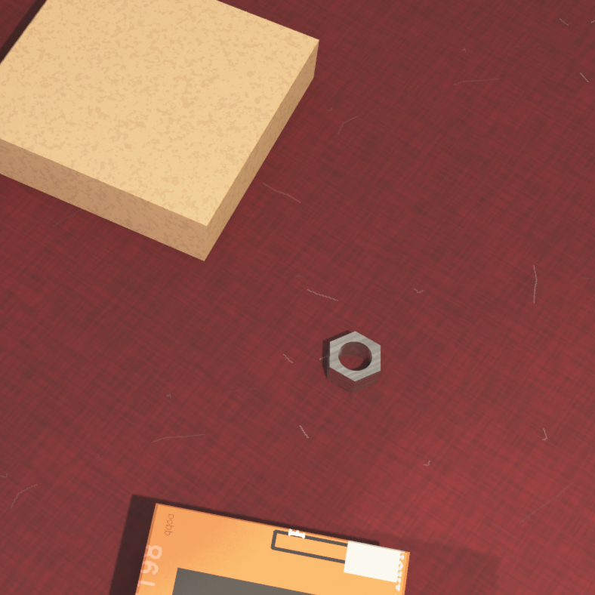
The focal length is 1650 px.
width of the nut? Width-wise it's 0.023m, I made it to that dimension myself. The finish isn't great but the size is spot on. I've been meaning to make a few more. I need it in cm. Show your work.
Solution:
Actual size ≈ 2.3 cm (from the question)
There's nothing to calculate: the width is 2.3 cm.
